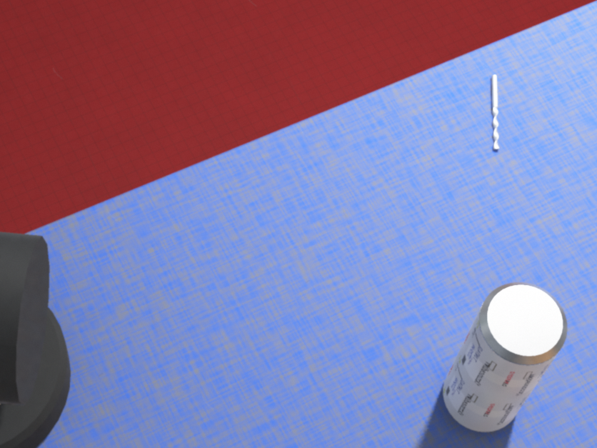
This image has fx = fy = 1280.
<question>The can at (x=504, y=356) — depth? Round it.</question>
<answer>Depth: 75 cm.</answer>
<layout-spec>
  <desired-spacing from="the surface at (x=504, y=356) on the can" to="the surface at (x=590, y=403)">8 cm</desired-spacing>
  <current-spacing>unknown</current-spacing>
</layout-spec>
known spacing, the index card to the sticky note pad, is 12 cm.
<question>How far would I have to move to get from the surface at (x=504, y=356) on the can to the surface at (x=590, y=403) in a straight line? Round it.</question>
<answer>16 cm or so.</answer>
